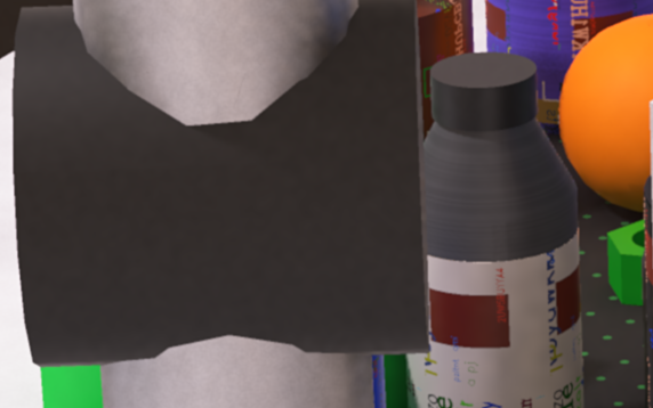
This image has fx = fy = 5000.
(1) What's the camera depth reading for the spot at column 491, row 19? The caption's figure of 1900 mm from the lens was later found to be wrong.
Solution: 1696 mm
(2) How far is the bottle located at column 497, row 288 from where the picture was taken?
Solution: 1404 mm
